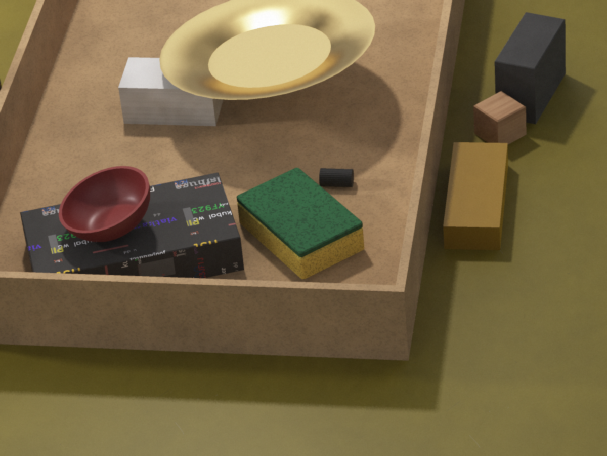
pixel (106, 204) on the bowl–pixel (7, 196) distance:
0.4 feet
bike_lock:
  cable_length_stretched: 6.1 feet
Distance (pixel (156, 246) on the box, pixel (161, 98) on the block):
0.7 feet
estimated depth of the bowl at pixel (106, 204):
6.9 feet
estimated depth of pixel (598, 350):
6.5 feet
